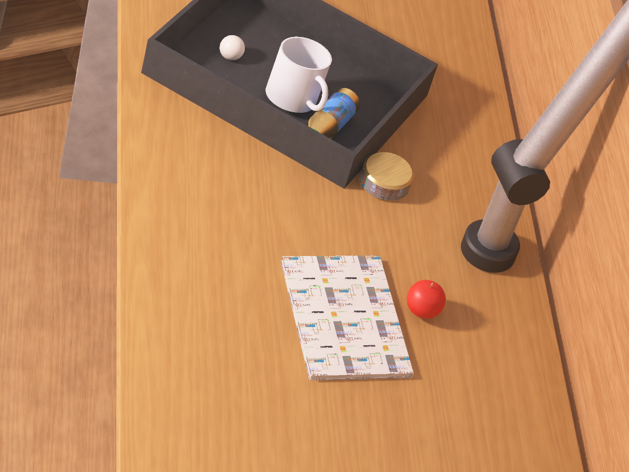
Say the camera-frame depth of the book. Approximately 2.88 metres.
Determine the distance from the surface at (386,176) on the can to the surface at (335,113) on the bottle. Approximately 0.14 metres.
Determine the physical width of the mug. Approximately 0.09 metres.
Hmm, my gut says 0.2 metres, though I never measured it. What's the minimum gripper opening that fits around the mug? Approximately 0.09 metres.
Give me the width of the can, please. Approximately 0.08 metres.
